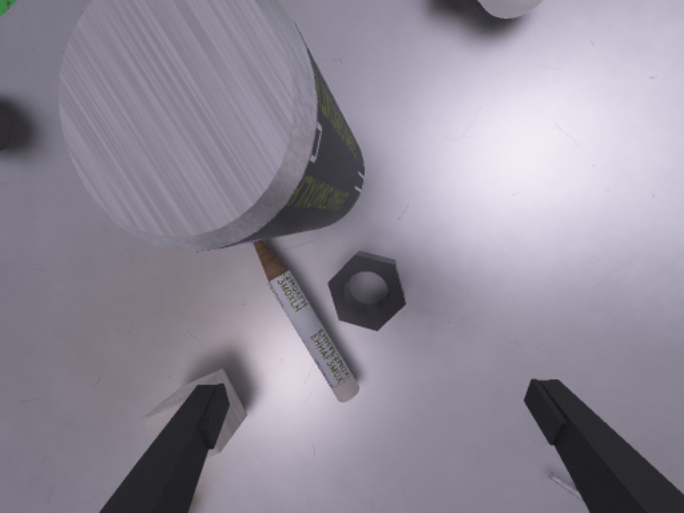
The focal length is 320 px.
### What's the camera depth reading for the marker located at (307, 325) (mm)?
187 mm

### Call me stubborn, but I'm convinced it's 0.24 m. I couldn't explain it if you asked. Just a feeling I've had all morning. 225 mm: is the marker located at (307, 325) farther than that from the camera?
no

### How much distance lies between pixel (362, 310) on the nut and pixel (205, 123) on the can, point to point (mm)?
134 mm

